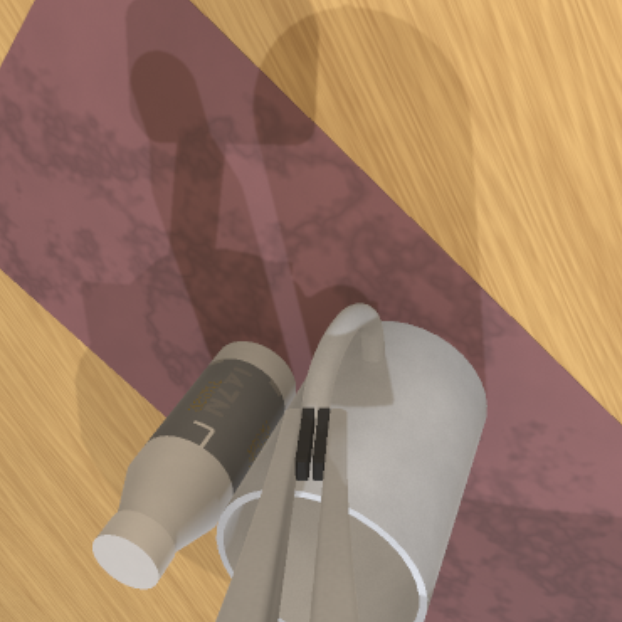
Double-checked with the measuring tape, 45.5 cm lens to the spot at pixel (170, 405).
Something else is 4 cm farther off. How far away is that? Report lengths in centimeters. 49.5 cm
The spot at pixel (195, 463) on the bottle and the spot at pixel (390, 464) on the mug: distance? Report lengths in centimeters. 8.9 cm
